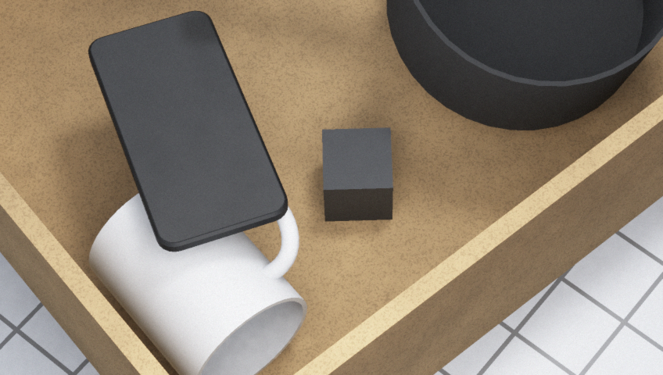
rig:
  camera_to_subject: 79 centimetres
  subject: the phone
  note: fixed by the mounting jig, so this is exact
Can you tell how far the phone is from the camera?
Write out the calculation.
Depth ~ 79.0 cm (given)
Answer: 79.0 cm
